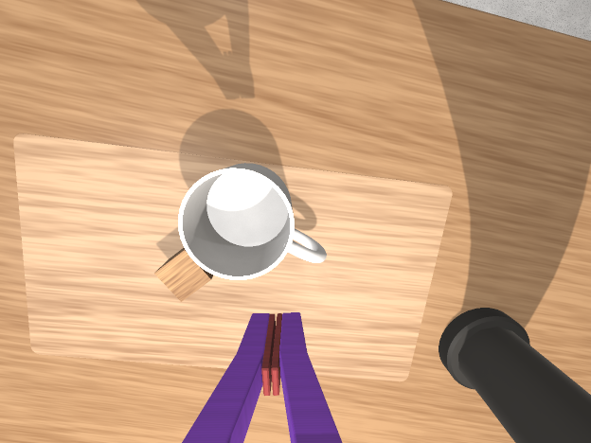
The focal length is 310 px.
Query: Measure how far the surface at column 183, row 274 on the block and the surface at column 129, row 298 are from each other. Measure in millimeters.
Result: 87 mm
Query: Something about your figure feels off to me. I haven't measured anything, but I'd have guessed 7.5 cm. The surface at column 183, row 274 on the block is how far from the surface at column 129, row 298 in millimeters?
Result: 87 mm
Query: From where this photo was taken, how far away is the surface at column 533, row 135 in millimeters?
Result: 291 mm
